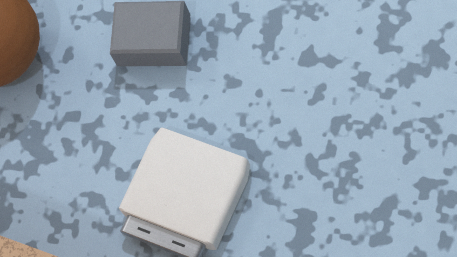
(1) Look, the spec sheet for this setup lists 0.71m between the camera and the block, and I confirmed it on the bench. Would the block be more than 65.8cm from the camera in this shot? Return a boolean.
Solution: true
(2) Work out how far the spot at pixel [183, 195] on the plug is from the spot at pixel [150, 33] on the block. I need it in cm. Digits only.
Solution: 7.8
